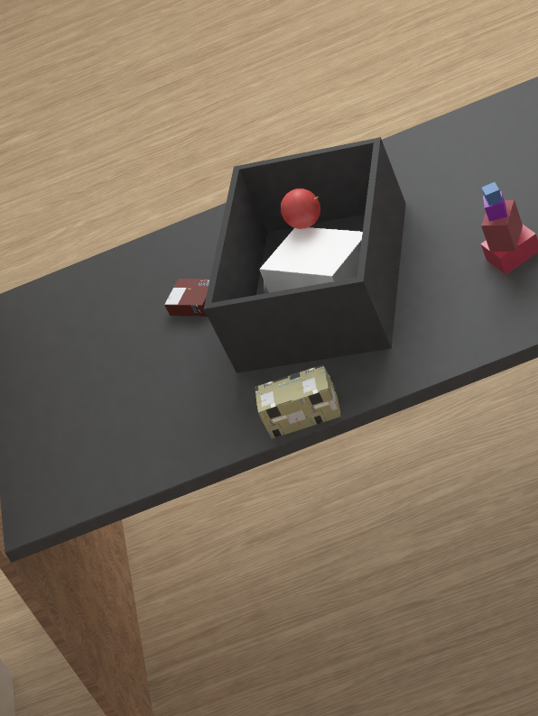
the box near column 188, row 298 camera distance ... 3.34 metres.
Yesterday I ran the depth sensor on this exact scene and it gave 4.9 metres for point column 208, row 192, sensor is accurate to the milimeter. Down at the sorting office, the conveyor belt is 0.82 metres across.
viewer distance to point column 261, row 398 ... 2.99 metres.
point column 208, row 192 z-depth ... 4.9 metres.
